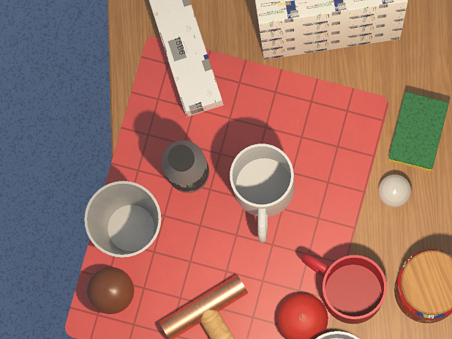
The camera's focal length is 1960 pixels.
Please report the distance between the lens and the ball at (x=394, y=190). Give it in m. ~2.36 m
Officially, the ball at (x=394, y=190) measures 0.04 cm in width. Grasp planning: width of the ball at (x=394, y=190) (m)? It looks closer to 0.04 m, so I'd double-check that 0.04 cm.
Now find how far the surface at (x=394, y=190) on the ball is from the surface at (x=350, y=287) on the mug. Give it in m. ~0.13 m
